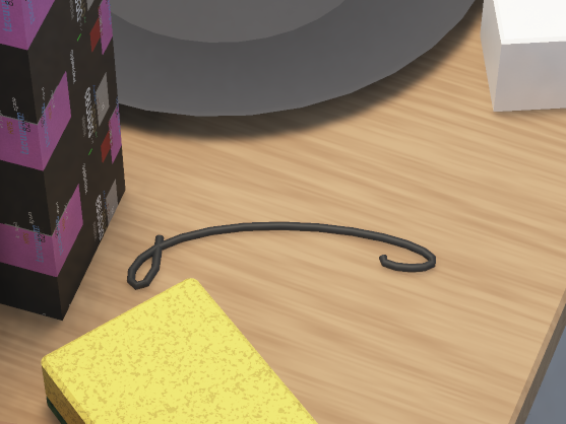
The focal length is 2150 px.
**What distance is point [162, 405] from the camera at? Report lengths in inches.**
The depth at point [162, 405] is 30in.

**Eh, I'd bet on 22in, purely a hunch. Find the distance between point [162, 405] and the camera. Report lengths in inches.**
Point [162, 405] is at a depth of 30in.

